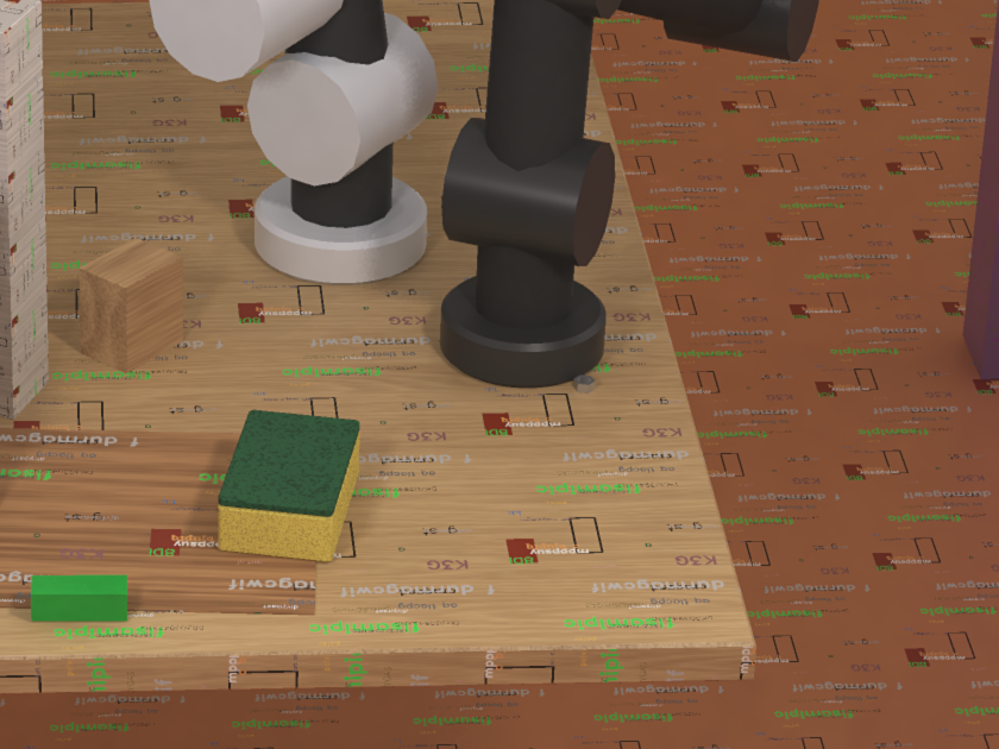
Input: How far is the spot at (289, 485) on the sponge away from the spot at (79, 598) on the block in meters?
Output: Roughly 0.17 m.
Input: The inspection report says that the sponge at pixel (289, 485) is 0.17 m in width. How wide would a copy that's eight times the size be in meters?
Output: That would be 1.36 m.
